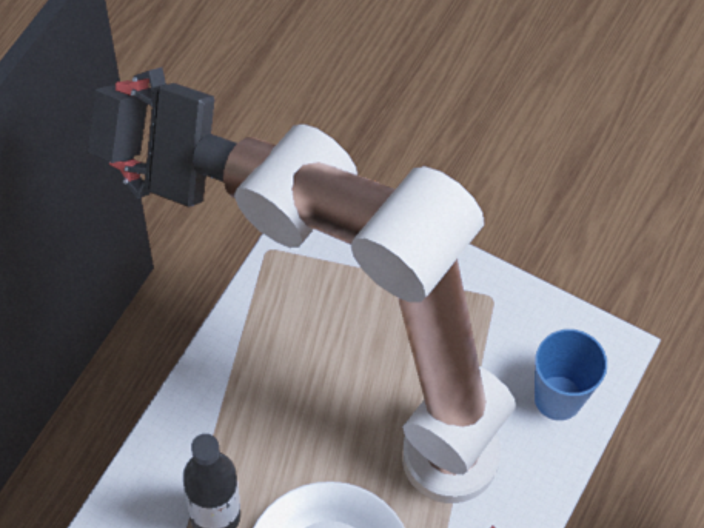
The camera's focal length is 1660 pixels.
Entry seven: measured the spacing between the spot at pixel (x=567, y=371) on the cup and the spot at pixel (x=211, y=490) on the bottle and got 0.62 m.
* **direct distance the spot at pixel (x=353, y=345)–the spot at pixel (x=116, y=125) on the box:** 0.56 m
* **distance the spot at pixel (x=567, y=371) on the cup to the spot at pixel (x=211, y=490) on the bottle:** 0.62 m
